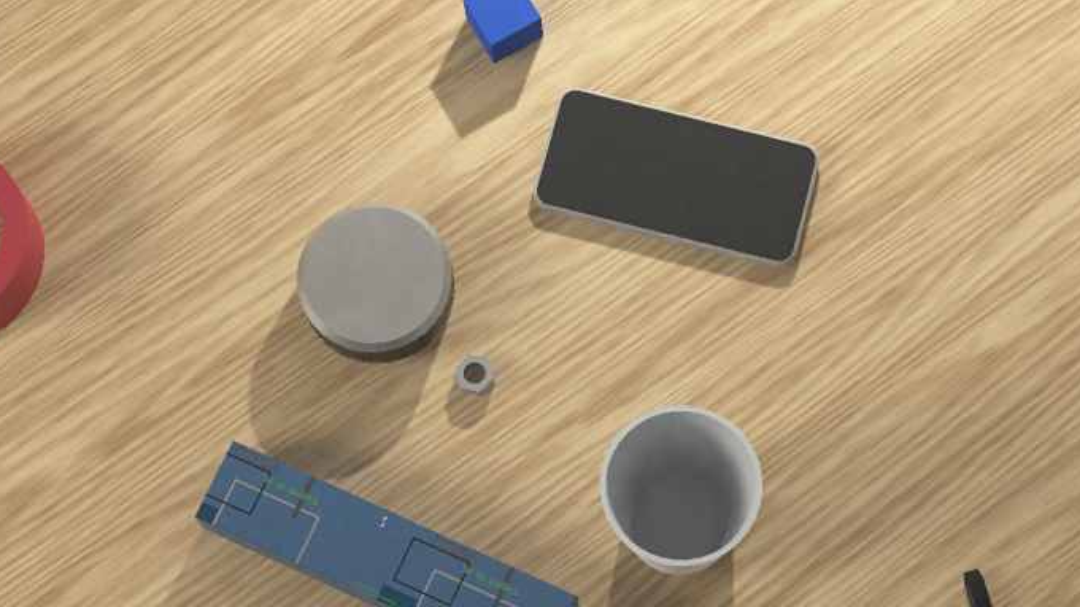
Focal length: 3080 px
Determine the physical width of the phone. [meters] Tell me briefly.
My estimate is 0.07 m.
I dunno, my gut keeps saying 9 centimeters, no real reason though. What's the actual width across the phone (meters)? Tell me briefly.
Somewhere near 0.07 m.
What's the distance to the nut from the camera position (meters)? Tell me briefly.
Its depth is about 1.7 m.
